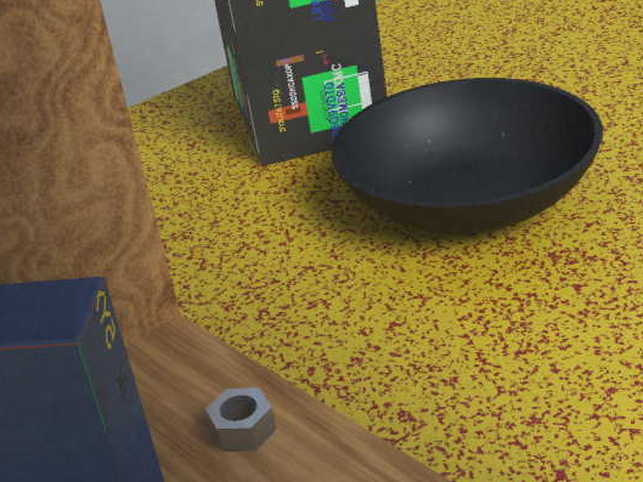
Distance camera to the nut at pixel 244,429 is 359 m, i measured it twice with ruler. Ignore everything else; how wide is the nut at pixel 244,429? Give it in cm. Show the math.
359 m can't be right, so I'll go by the picture.
Depth: about 35.9 cm
Edges: (210, 427), (271, 412)
Size in pixels = sqrt((271 - 210)^2 + (427 - 412)^2) = 63 px
Focal length: about 1120 px
Actual size = depth * size in pixels / focal length = 35.9 * 63 / 1120 = 2.0 cm
